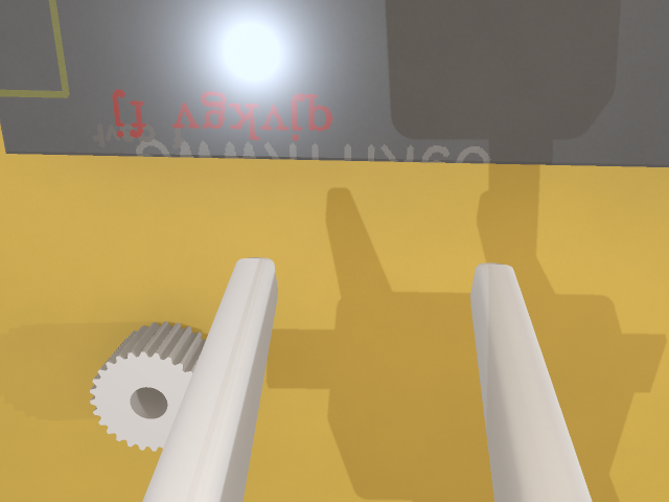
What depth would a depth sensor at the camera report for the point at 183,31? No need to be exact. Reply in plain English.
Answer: It's roughly 0.13 meters from the lens.
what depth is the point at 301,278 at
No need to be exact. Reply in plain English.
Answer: It's 0.18 meters away.
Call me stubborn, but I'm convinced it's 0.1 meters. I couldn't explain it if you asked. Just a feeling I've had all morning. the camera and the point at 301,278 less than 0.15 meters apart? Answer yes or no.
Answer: No
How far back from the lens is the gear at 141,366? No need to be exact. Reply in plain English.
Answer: Depth: 0.17 meters.
